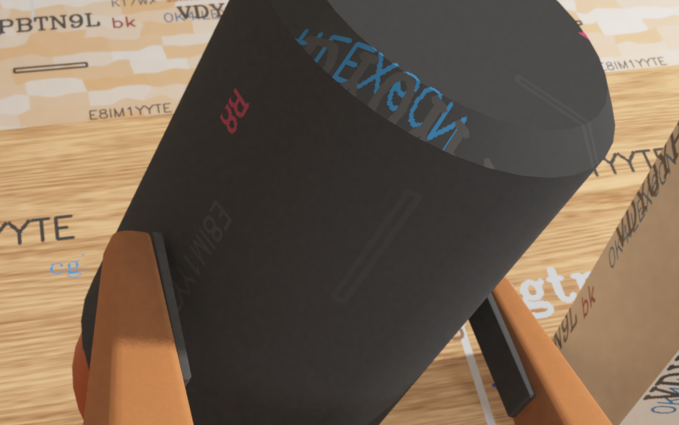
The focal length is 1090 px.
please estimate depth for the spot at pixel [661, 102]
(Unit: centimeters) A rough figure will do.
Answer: 54
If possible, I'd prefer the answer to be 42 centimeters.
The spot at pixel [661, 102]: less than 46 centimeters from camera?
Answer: no
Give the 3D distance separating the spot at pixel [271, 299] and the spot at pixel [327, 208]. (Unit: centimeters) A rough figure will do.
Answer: 3
